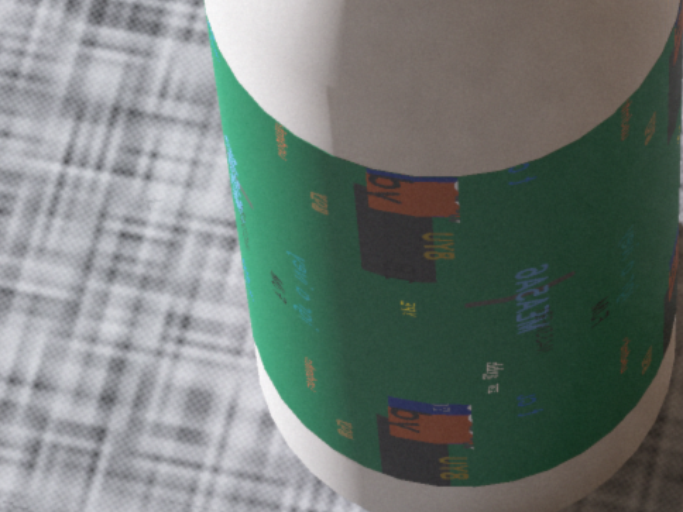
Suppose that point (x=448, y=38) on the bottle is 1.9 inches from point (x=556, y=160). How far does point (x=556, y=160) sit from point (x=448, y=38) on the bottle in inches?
1.9 inches
